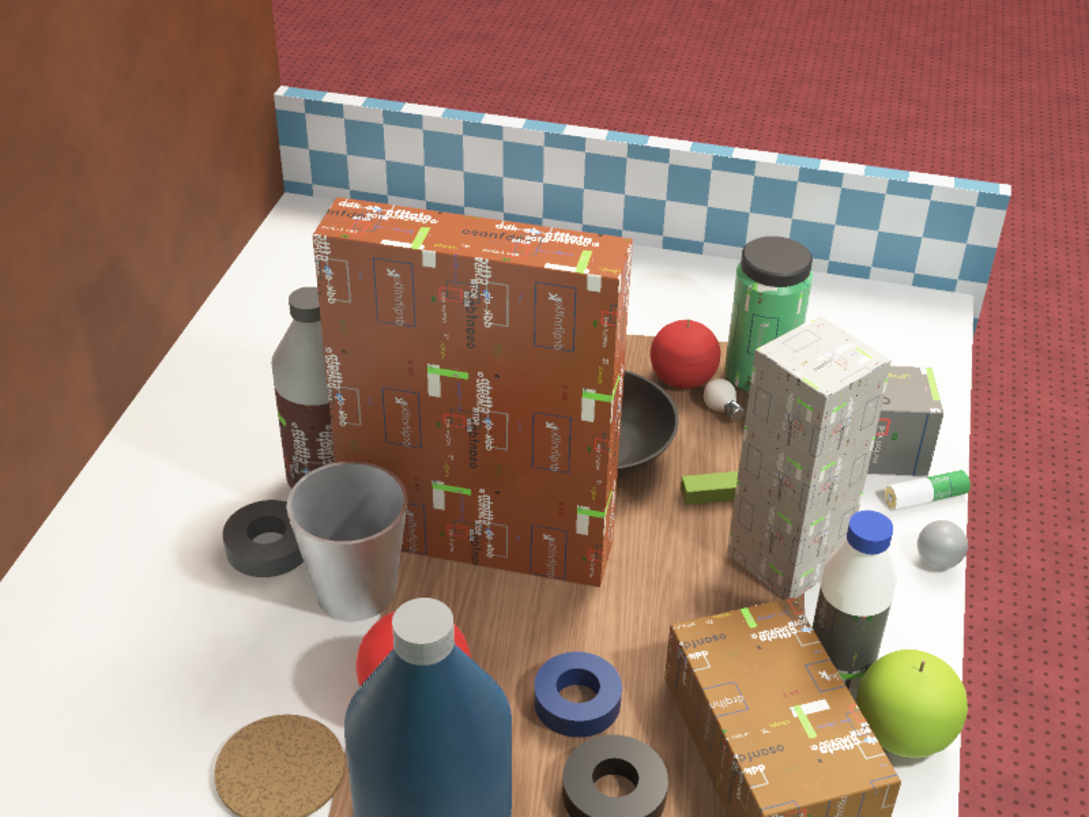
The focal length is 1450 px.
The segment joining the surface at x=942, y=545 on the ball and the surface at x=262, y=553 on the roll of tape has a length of 54 centimetres.
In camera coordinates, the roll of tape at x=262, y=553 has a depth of 115 centimetres.
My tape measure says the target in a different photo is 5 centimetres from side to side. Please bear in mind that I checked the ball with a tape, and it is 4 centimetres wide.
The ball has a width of 4 centimetres.
